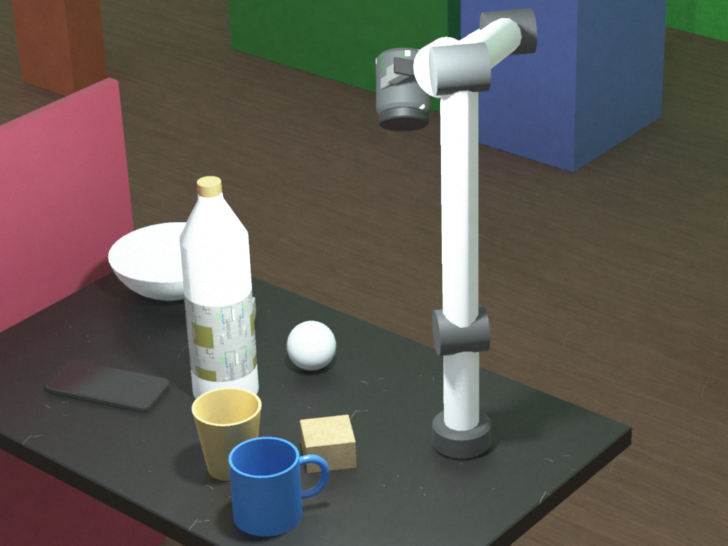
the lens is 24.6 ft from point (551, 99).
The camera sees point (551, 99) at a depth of 24.6 ft.
